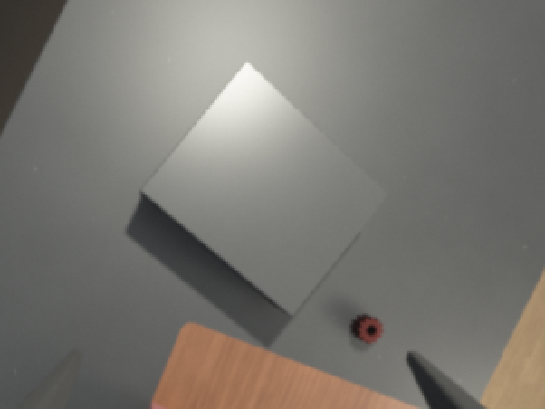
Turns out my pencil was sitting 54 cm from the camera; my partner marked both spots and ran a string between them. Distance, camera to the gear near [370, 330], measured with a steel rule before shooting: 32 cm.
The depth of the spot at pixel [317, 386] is 31 cm.
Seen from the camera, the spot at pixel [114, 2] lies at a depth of 29.1 cm.
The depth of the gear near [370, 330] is 32 cm.
